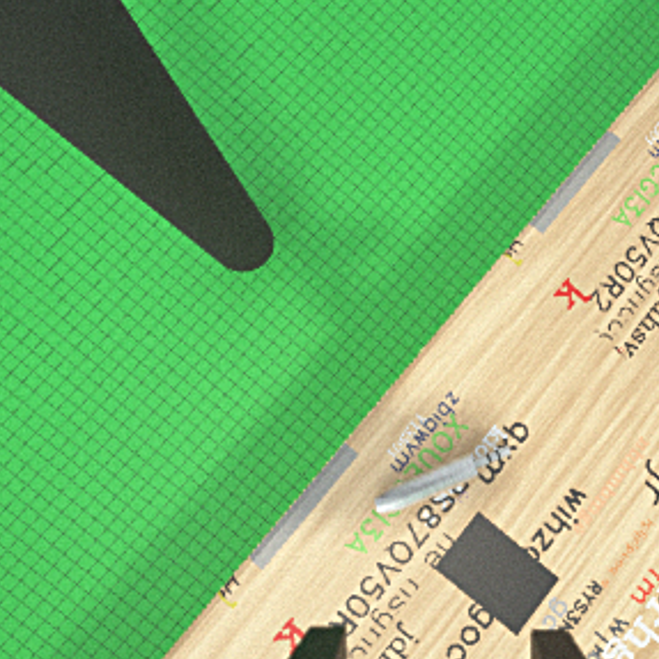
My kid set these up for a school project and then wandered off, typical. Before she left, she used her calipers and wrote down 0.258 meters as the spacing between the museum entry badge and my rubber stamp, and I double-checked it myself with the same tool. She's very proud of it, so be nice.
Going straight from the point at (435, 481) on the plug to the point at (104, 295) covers 0.782 meters.
